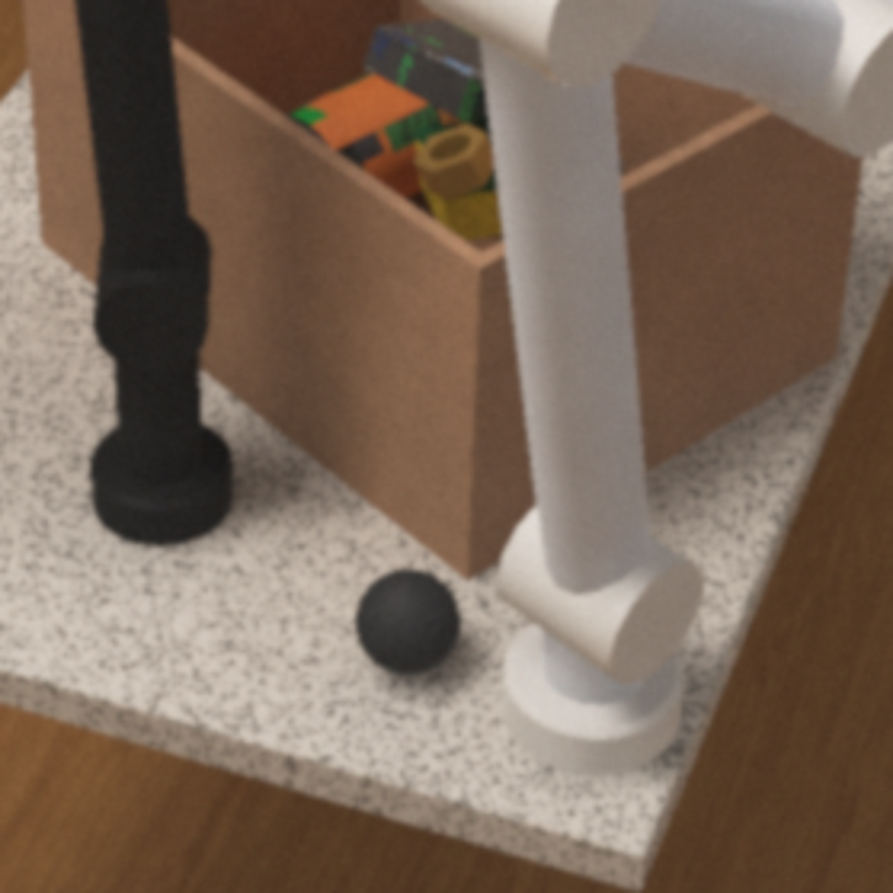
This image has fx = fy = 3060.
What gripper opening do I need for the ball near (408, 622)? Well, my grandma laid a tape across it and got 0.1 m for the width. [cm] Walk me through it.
Real size ≈ 10.0 cm, as given
There's nothing to calculate: the width is 10.0 cm.
